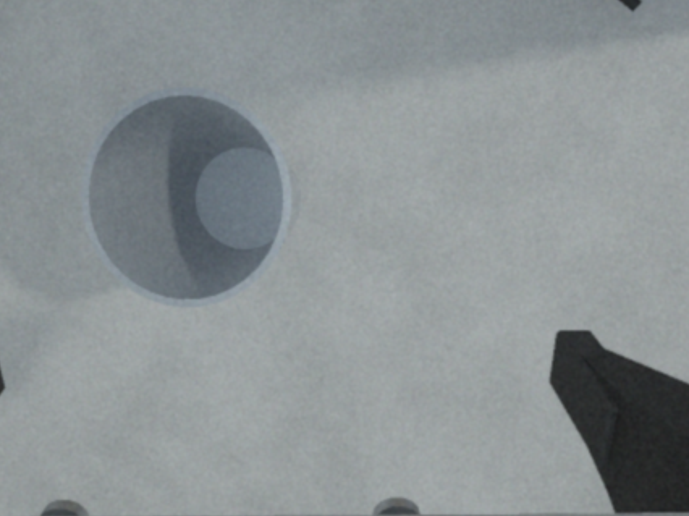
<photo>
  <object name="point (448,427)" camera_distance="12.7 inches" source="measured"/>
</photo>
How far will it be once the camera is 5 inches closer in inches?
7.7 inches.
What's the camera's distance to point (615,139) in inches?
11.9 inches.
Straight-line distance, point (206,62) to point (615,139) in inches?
8 inches.
